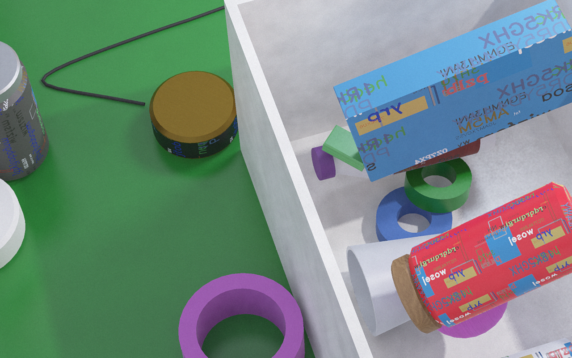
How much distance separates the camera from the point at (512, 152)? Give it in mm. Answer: ~1254 mm
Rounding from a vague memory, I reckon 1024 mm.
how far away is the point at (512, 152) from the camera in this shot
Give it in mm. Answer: ~1254 mm
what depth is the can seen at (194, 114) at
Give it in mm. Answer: ~1251 mm
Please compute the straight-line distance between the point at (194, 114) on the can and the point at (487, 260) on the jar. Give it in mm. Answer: ~386 mm
